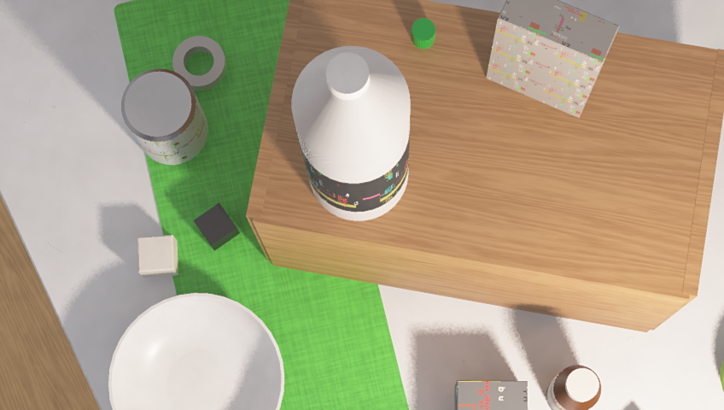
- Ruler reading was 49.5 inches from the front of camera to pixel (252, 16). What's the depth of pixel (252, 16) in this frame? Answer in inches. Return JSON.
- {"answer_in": 49.5}
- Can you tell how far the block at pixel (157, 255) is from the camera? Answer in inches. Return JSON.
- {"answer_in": 47}
